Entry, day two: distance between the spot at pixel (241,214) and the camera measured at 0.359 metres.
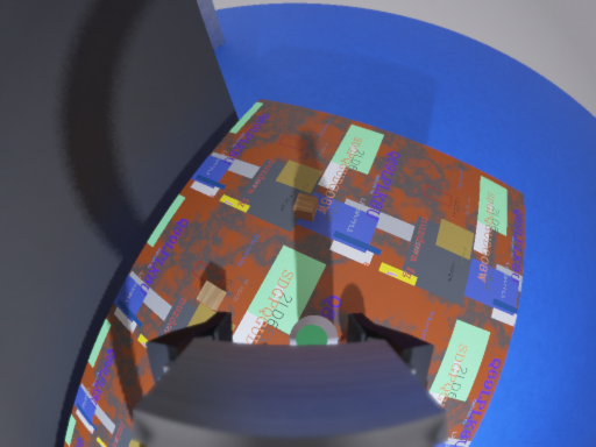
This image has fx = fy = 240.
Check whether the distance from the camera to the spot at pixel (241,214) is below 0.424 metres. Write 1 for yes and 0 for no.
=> 1
